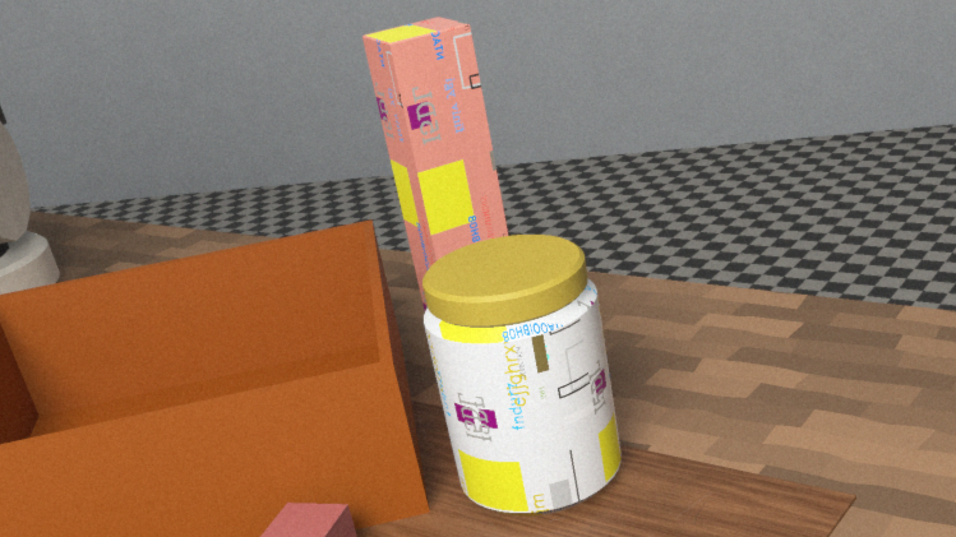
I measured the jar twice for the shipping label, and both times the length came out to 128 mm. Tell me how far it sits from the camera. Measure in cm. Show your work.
Actual size: about 12.8 cm (given)
Endpoints: (496, 237), (551, 511)
Size in pixels = sqrt((551 - 496)^2 + (511 - 237)^2) = 279 px
Focal length: about 1170 px
Depth = focal length * actual size / size in pixels = 1170 * 12.8 / 279 = 53.7 cm
